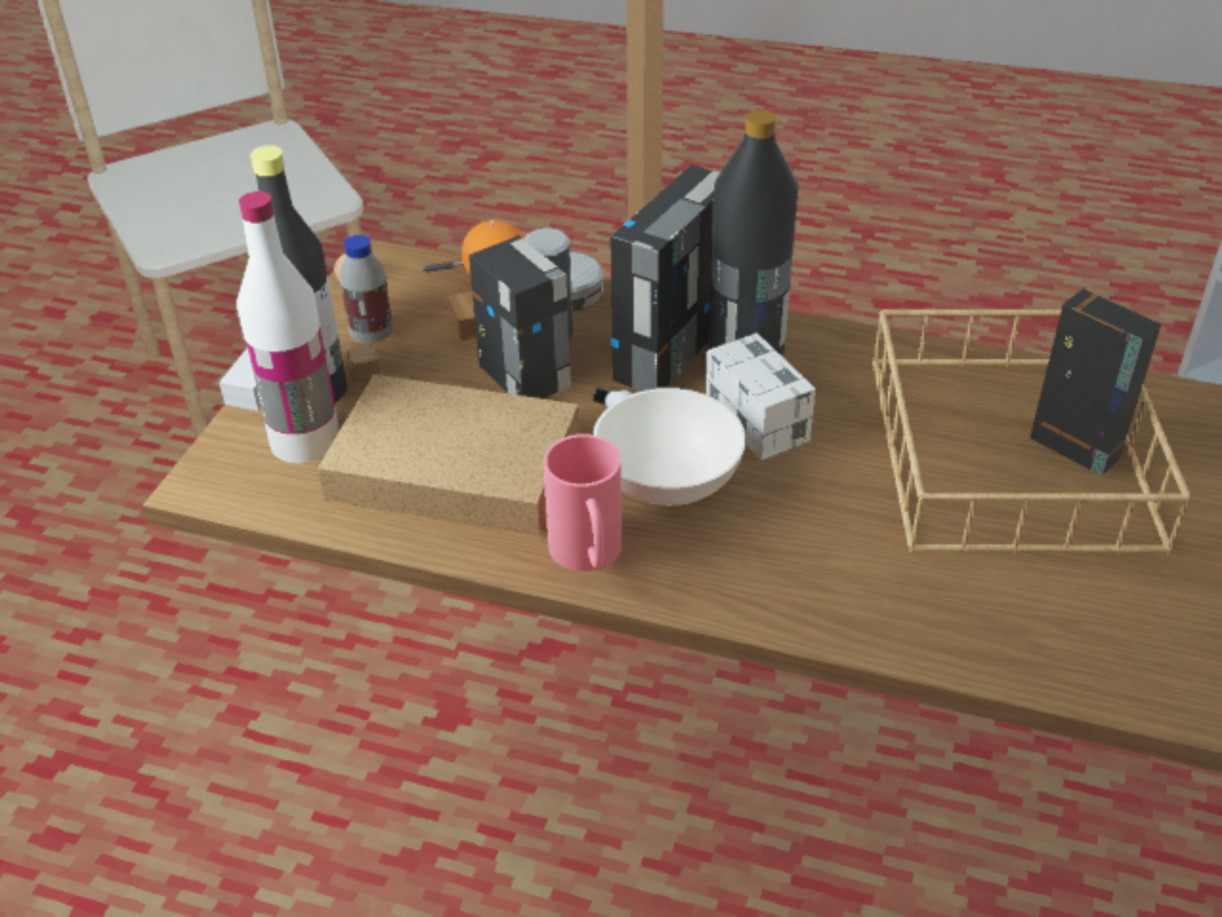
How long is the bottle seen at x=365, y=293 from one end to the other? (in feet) 0.4
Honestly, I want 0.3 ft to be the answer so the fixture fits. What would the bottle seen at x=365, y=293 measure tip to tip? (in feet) 0.4
